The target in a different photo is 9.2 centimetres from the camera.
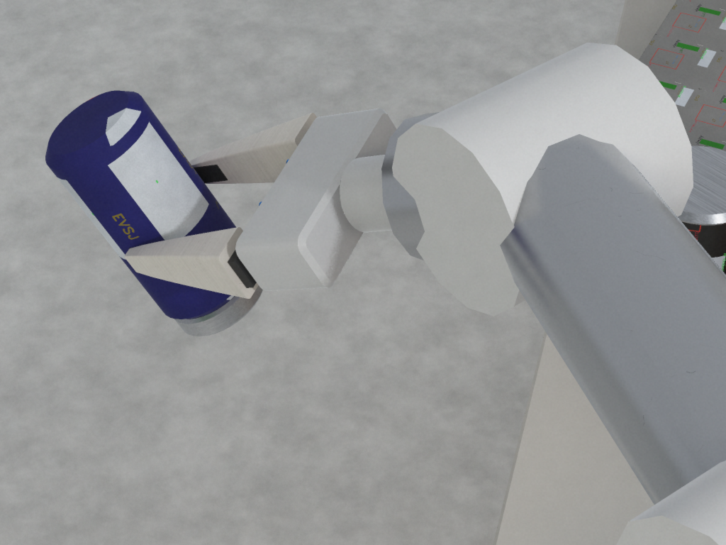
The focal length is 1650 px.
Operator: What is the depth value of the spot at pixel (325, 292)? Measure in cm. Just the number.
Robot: 242.5
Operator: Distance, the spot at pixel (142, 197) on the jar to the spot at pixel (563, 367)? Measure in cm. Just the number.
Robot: 29.4
